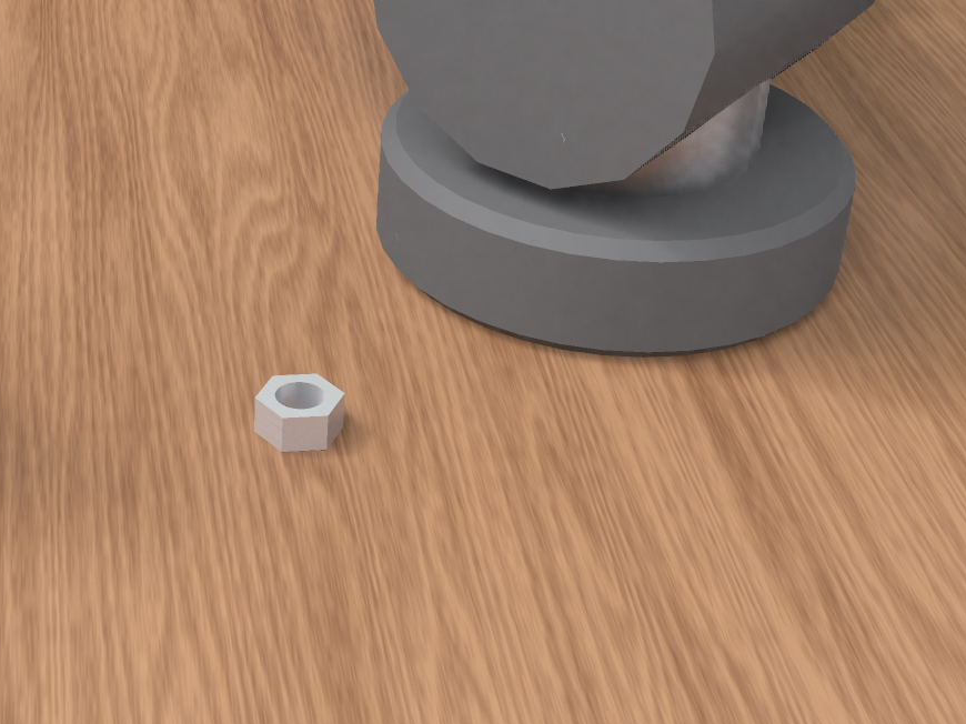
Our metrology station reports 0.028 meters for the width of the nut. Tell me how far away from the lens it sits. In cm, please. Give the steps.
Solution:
True span = 2.8 cm, as given
Opposite edges: (254, 413), (343, 413)
Span in the image = 343 - 254 = 89 px
Focal length: about 2110 px
Distance = focal length * true span / span in the image = 2110 * 2.8 / 89 = 66.4 cm
